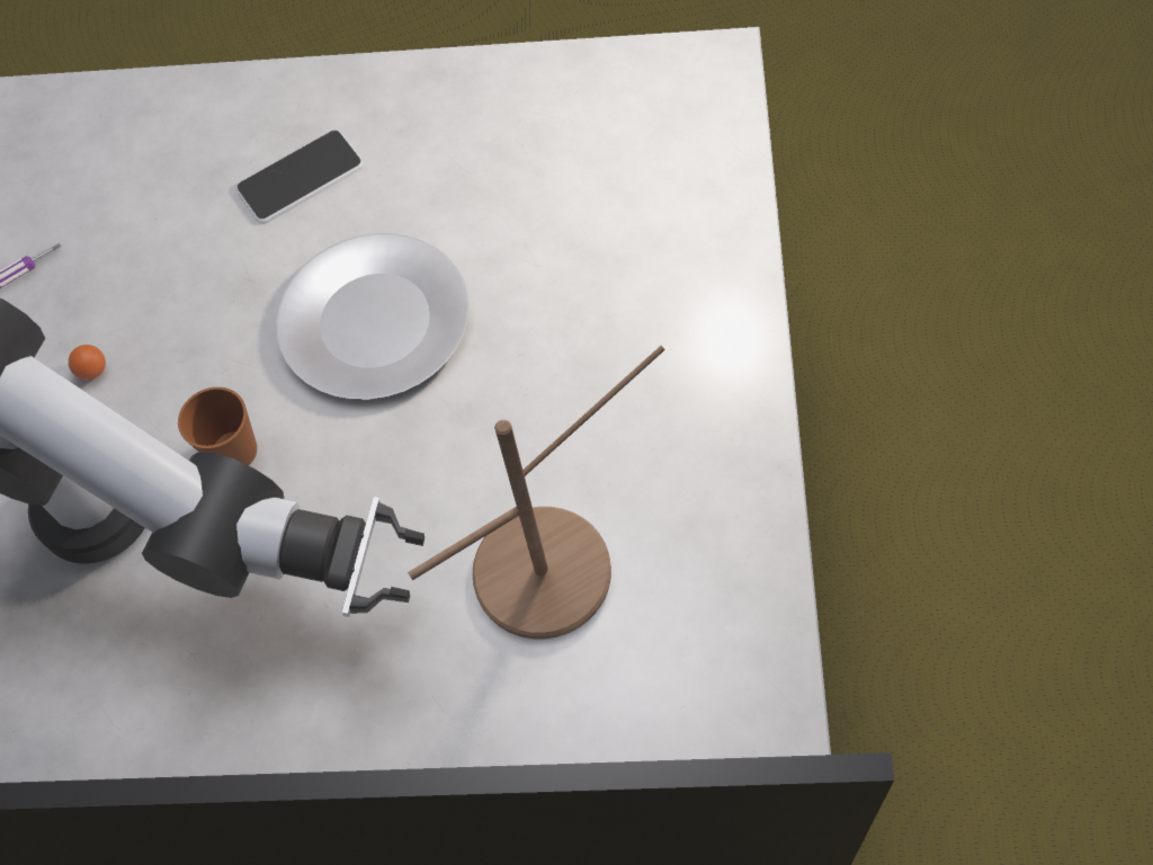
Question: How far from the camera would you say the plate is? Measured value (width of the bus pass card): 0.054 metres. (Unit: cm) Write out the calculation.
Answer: Real size: about 21.6 cm
Endpoints: (277, 315), (467, 315)
Apparent size = 467 - 277 = 190 px
Focal length: about 1400 px
Distance = focal length * real size / apparent size = 1400 * 21.6 / 190 = 159.2 cm
